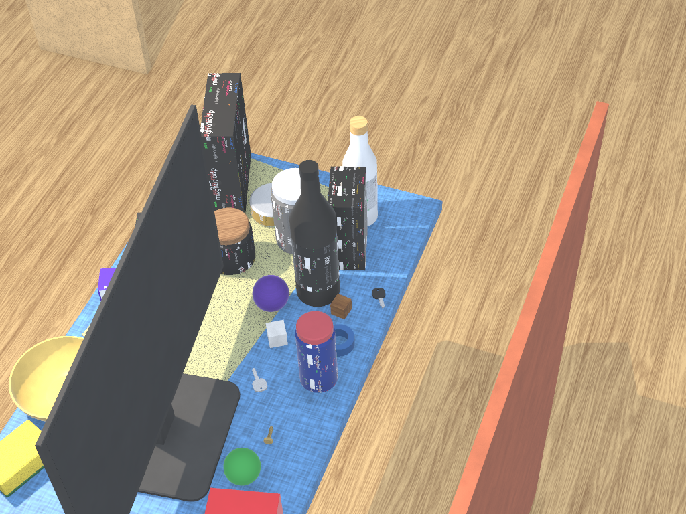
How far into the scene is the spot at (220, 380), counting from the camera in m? It's roughly 1.88 metres from the lens.
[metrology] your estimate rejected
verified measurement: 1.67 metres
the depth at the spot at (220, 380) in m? Based on your figure, 1.67 metres.
